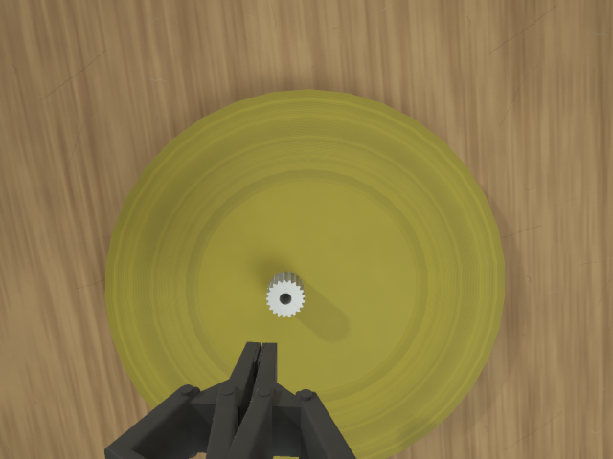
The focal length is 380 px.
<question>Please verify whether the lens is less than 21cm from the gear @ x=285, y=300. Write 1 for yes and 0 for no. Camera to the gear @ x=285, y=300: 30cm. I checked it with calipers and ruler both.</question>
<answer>0.</answer>
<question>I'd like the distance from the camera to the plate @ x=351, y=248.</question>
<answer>About 32cm.</answer>
